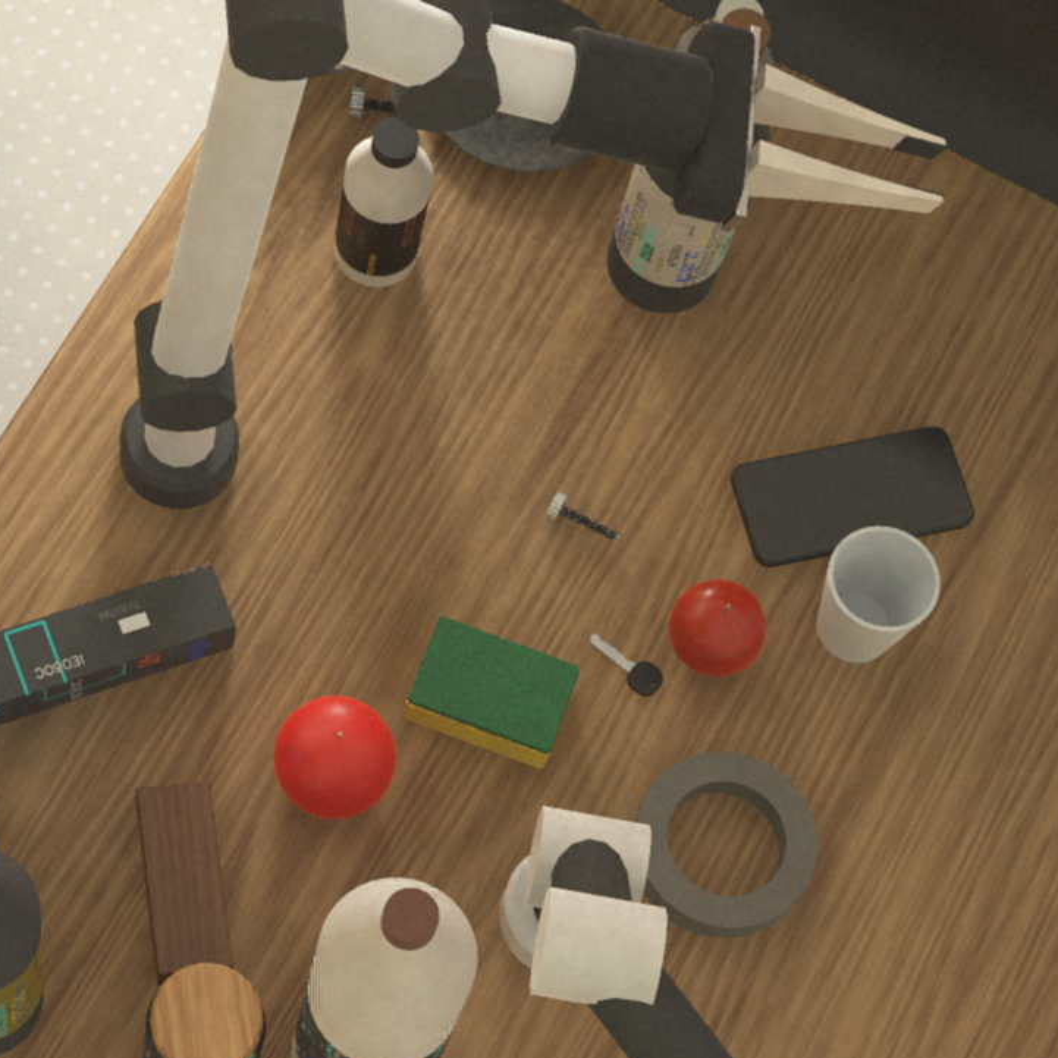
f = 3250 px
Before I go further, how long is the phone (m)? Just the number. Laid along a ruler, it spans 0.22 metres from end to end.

0.22

